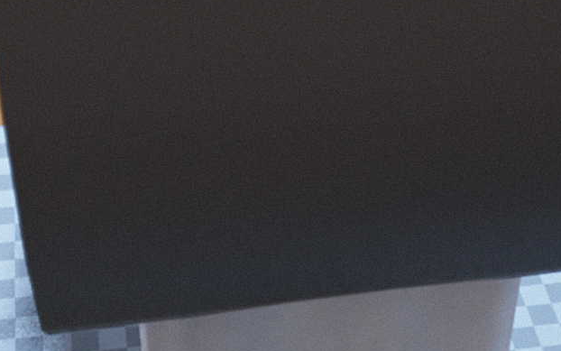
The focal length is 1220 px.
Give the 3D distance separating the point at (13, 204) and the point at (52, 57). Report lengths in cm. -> 51.5 cm.
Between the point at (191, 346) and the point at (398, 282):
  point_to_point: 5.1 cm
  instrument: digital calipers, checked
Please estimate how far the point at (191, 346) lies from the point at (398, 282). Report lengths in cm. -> 5.1 cm.
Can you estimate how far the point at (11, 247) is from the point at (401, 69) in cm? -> 52.4 cm.
